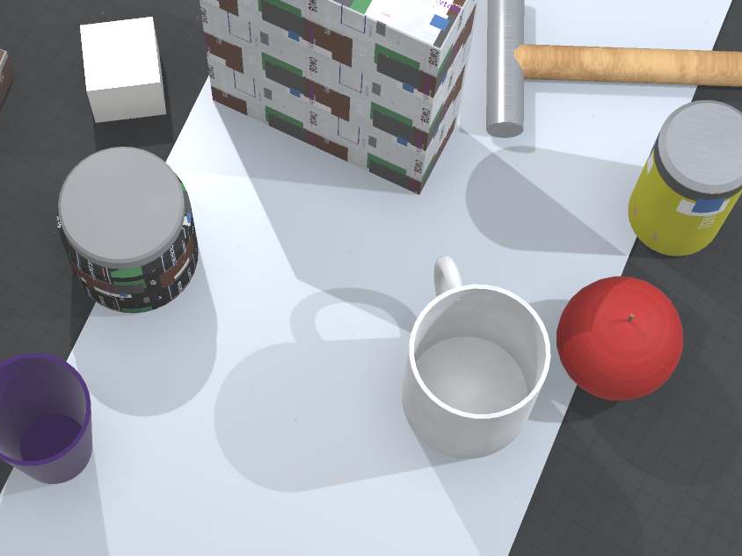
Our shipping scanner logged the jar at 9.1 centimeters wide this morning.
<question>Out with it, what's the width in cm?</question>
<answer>9.1</answer>
